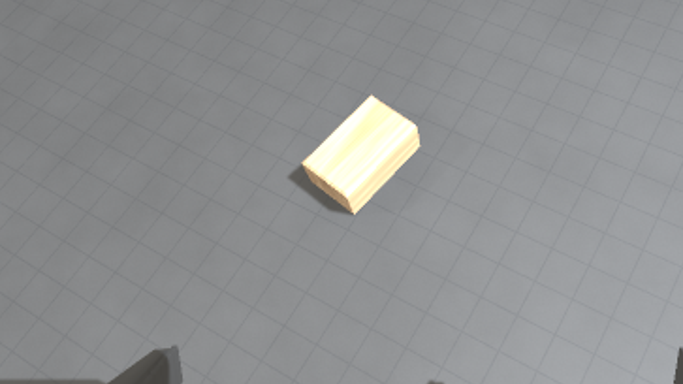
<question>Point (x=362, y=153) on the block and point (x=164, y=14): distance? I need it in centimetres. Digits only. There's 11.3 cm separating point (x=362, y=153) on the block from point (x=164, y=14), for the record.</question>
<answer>11.3</answer>
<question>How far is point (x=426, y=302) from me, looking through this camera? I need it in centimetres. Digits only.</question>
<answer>16.7</answer>
